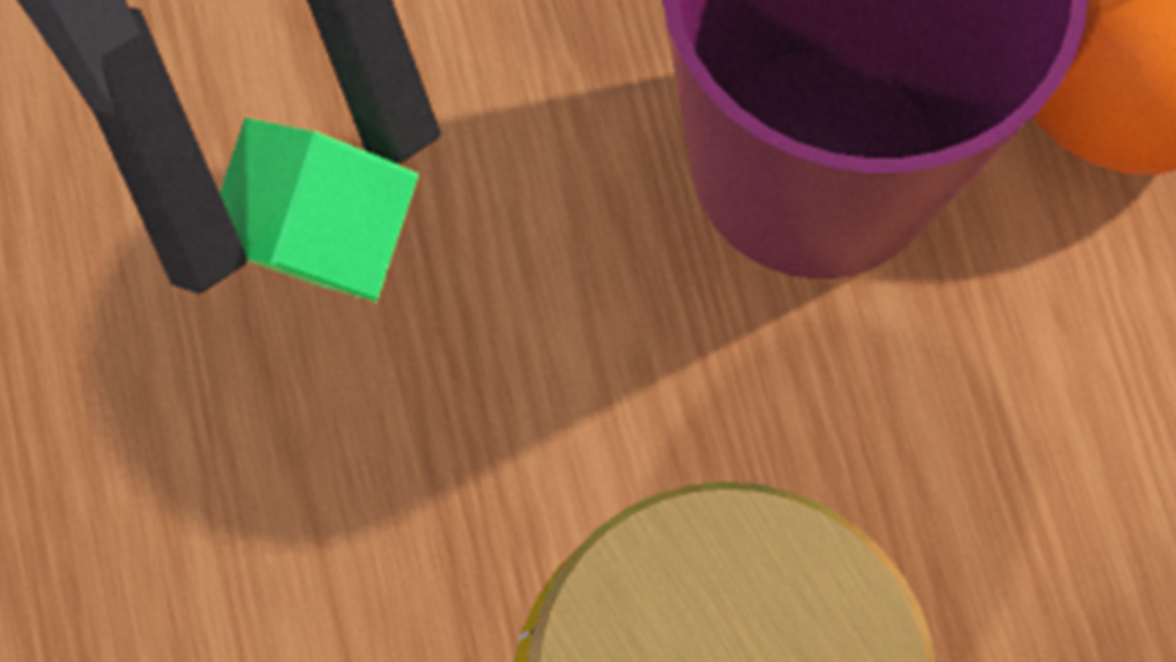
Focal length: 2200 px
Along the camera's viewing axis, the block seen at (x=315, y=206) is 30 cm out.
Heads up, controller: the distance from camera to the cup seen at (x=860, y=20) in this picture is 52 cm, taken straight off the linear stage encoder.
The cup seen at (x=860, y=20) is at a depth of 52 cm.
